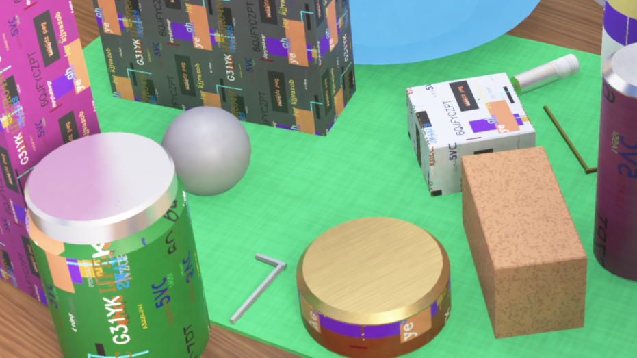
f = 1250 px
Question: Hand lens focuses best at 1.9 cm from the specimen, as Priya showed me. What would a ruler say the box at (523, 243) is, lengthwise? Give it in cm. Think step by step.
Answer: Distance from the camera ~ 70.4 cm
Endpoints: (499, 151), (550, 331)
Apparent span = sqrt((550 - 499)**2 + (331 - 151)**2) = 187 px
Actual span = distance from the camera * apparent span / focal length = 70.4 * 187 / 1250 = 10.5 cm
